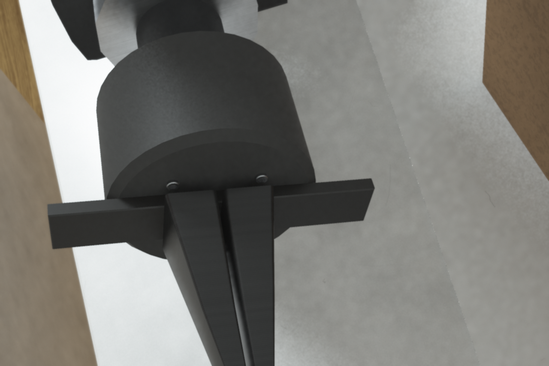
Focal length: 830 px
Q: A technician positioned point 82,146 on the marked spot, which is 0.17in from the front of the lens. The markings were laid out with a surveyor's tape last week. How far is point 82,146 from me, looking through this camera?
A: I think there's been a mix-up: it looks like 21.1in, not 0.17in.
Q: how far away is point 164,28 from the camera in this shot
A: 14.4in.
